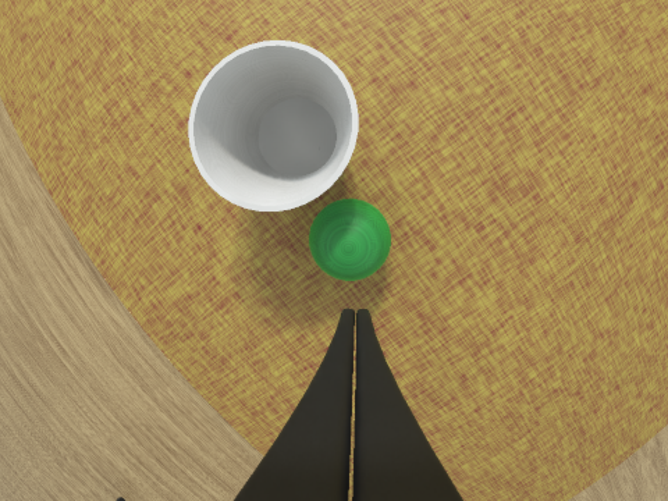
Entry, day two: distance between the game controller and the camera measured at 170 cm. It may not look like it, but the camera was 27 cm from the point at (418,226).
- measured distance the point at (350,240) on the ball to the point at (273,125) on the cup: 10.6 cm
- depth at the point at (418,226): 27 cm
